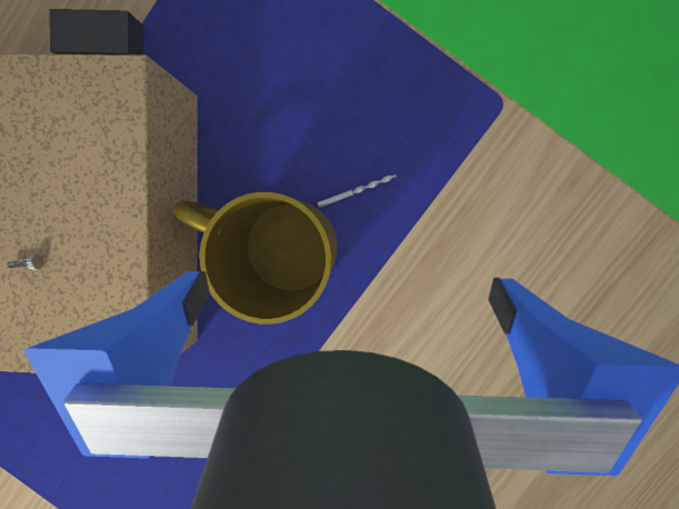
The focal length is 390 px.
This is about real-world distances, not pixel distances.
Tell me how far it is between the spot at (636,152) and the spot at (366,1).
approximately 1239 millimeters
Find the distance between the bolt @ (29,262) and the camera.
approximately 232 millimeters
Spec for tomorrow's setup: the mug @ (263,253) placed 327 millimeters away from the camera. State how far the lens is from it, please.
approximately 311 millimeters
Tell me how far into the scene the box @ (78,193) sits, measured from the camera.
approximately 237 millimeters
